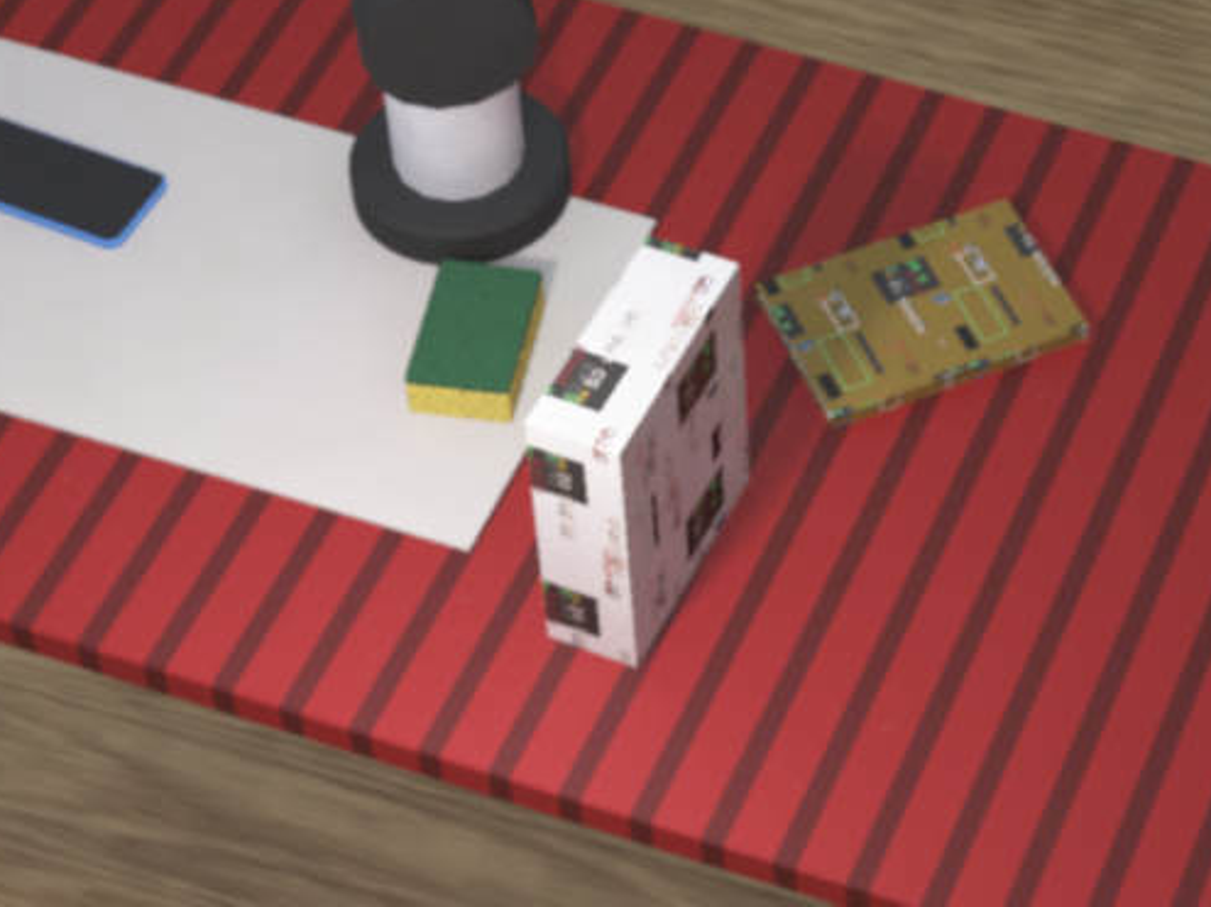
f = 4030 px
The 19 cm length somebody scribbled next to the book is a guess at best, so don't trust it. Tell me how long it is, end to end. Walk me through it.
Depth ~ 257.5 cm
Edges: (794, 357), (1047, 266)
Size in the image = sqrt((1047 - 794)**2 + (357 - 266)**2) = 269 px
Actual size = depth * size in the image / focal length = 257.5 * 269 / 4030 = 17.2 cm
